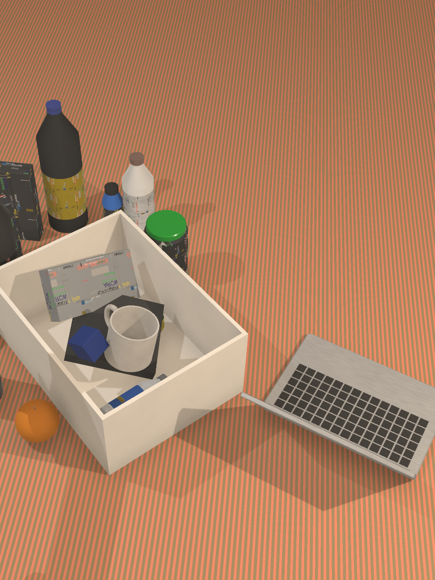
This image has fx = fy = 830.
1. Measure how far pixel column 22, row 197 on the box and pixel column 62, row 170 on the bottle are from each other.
0.1 meters
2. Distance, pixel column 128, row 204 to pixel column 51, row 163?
0.18 meters
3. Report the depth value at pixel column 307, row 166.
2.04 meters
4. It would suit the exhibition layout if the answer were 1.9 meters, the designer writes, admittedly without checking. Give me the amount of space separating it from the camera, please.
2.04 meters
